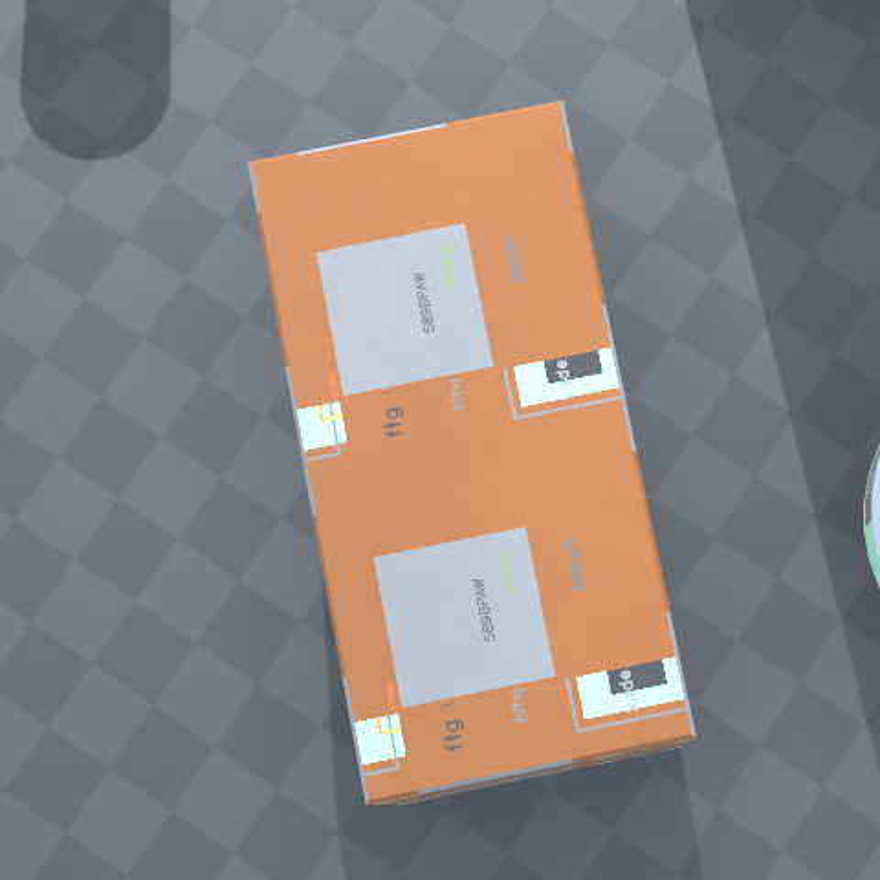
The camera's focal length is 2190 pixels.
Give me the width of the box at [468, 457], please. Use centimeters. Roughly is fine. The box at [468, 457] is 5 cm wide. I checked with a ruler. 5 cm
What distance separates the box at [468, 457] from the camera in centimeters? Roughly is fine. 34 cm
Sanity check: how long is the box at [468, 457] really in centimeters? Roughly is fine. 10 cm
